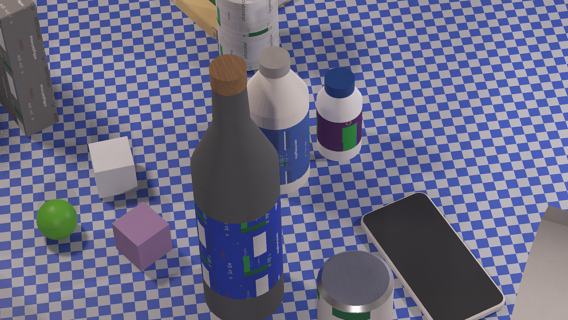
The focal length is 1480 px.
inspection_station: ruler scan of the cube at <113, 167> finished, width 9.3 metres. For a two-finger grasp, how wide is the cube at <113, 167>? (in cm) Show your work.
9.3 metres can't be right, so I'll go by the picture.
Distance from the camera ≈ 145.8 cm
Opposite edges: (93, 171), (133, 162)
Size in pixels = √((133 - 93)² + (171 - 162)²) = 41 px
Real size = distance from the camera × size in pixels / focal length = 145.8 × 41 / 1480 = 4.0 cm
